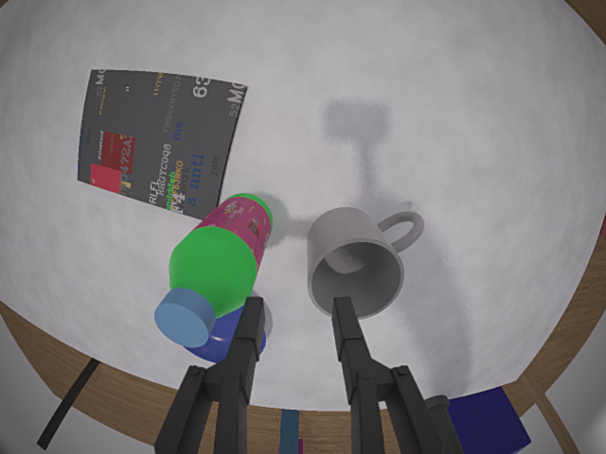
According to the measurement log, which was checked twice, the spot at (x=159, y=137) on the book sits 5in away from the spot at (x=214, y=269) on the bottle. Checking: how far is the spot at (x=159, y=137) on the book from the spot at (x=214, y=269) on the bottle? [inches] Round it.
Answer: 5in.
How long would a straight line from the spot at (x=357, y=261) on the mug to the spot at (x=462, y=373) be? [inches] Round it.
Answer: 11in.
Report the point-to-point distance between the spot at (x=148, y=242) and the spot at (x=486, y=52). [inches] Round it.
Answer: 13in.
